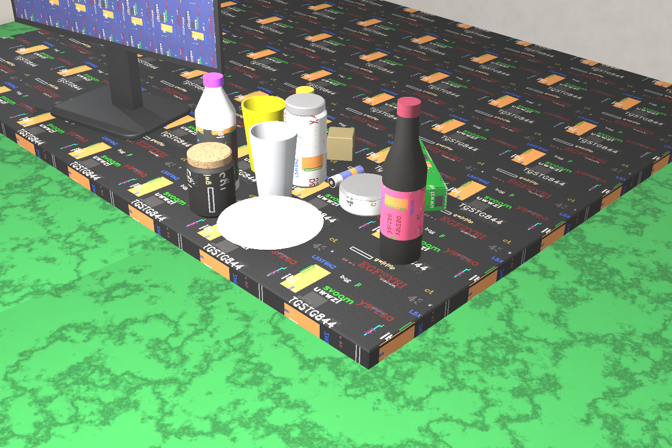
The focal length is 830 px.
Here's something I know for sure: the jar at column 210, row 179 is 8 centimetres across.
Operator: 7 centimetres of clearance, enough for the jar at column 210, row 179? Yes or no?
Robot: no
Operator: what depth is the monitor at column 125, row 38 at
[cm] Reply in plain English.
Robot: Measured from the camera, the monitor at column 125, row 38 is 171 centimetres away.
